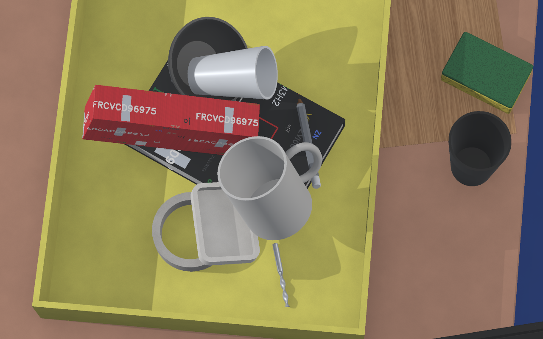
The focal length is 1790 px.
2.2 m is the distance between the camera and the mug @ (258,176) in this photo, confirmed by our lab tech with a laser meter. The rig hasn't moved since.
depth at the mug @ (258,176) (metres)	2.2
